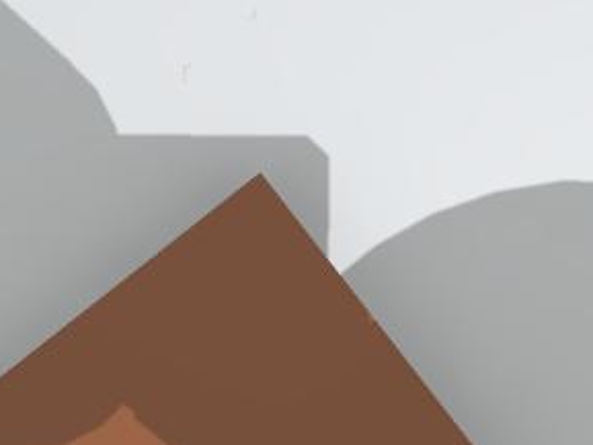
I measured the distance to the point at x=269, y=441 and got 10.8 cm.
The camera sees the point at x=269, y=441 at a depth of 10.8 cm.
